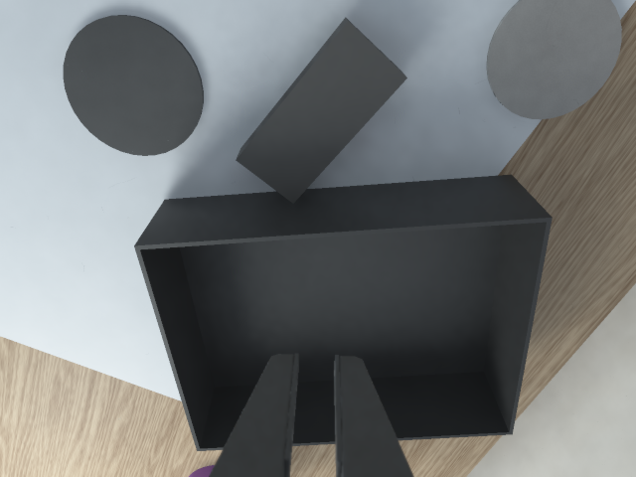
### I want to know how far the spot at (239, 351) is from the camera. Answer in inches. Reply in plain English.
The spot at (239, 351) has a depth from the camera of 19 in.

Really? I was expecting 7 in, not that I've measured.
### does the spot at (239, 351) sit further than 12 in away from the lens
Yes

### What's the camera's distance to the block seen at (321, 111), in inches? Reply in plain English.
Along the camera's viewing axis, the block seen at (321, 111) is 13 in out.

